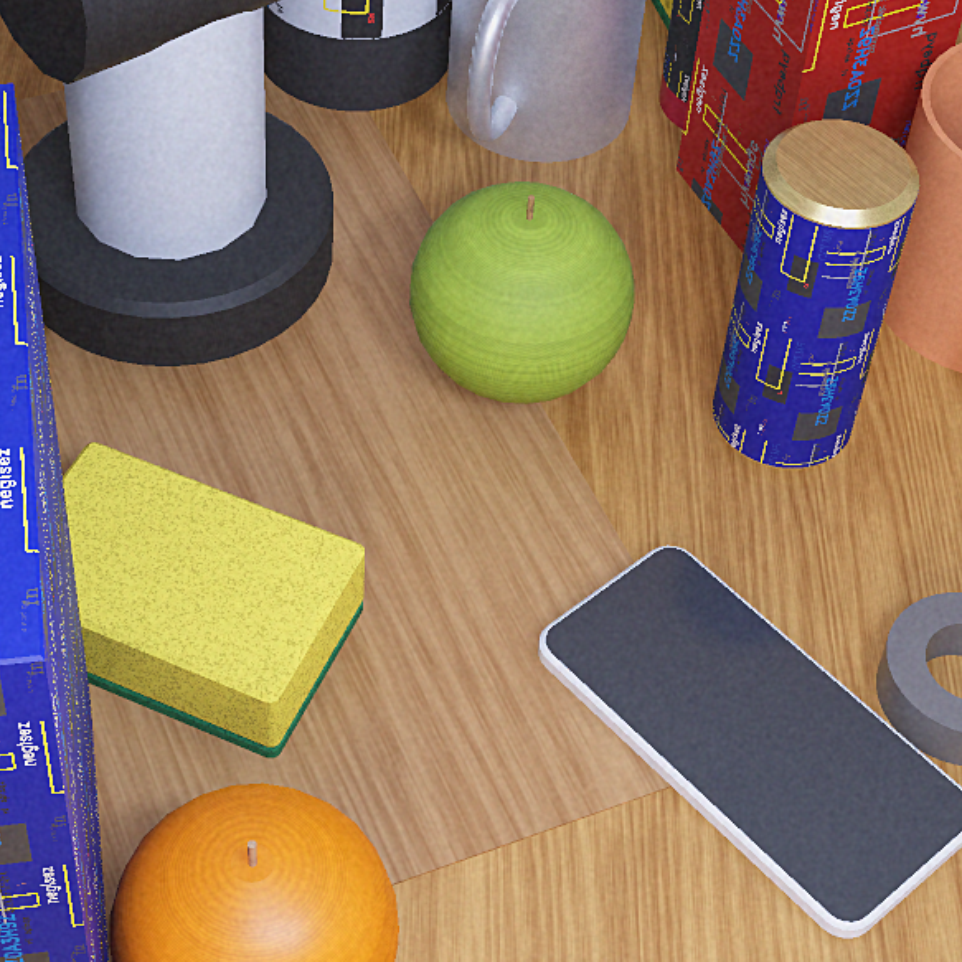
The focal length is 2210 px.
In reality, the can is 5 cm wide.
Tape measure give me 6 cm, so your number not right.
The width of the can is 6 cm.
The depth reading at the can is 89 cm.
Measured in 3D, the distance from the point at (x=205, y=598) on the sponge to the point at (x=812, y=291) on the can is 27 cm.
